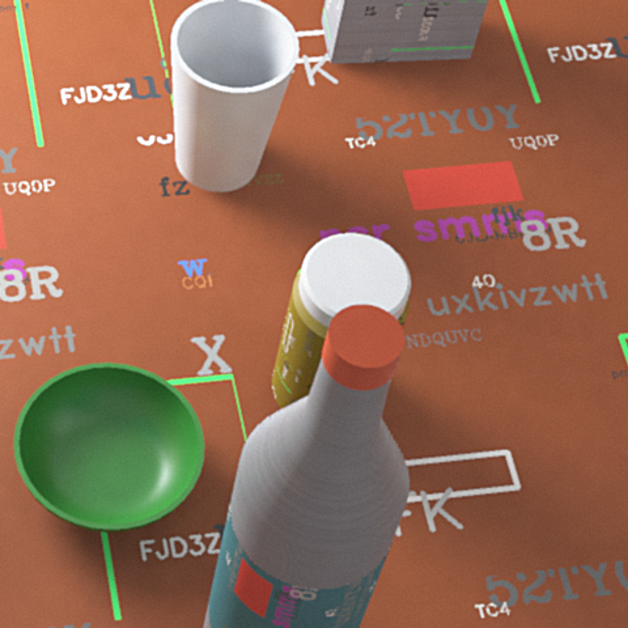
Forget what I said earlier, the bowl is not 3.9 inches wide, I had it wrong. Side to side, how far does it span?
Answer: Around 4 inches across.
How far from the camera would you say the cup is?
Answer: Maybe 42.5 inches.
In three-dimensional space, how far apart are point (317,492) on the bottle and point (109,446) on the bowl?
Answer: Approximately 10.4 inches.
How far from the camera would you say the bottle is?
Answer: Roughly 31.3 inches from the viewpoint.
